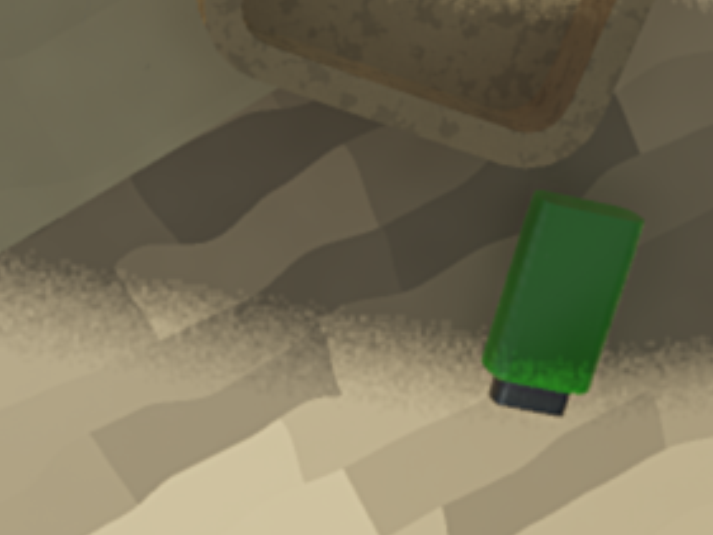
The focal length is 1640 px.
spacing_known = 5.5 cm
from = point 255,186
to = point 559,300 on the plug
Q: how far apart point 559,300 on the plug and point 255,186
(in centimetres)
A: That's given as 5.5 centimeters.
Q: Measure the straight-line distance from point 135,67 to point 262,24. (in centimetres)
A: It comes to 2.2 centimeters.
